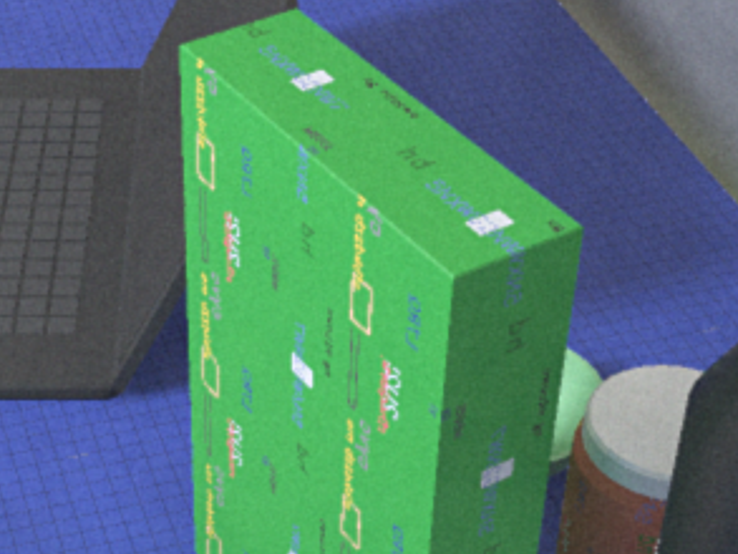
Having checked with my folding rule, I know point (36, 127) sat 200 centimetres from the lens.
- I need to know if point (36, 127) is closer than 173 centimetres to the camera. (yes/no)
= no
